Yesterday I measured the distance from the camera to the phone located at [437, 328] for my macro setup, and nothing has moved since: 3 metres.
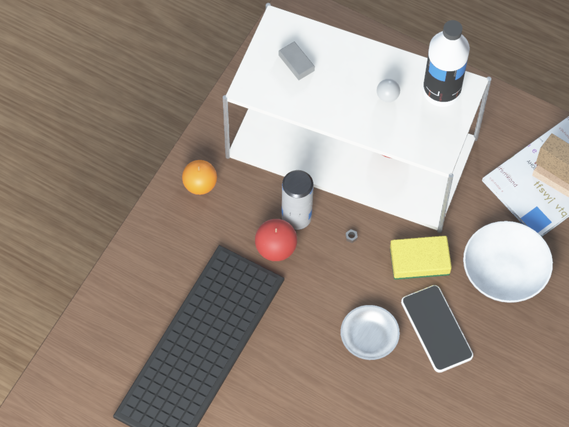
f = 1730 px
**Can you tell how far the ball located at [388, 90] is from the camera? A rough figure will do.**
That's 2.9 metres.

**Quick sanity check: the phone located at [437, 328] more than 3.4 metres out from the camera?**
no

